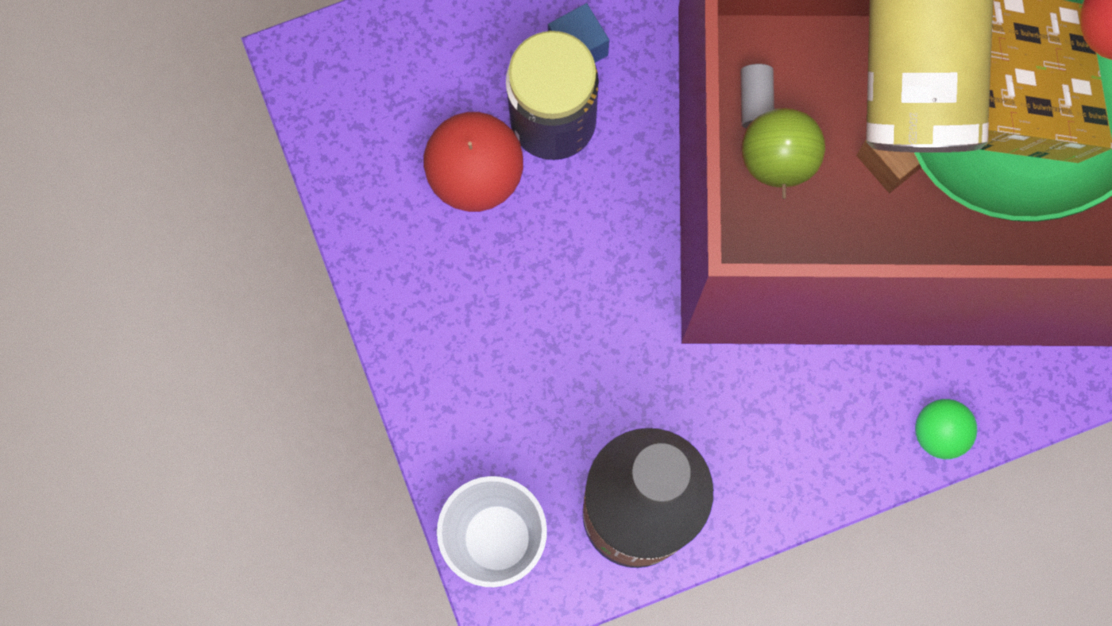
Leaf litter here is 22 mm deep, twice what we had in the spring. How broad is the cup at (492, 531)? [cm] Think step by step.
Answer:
Depth ≈ 102.1 cm
Edge pixels: (438, 531), (546, 531)
Apparent span = 546 - 438 = 108 px
Focal length ≈ 1540 px
True span = depth · apparent span / focal length = 102.1 · 108 / 1540 = 7.2 cm
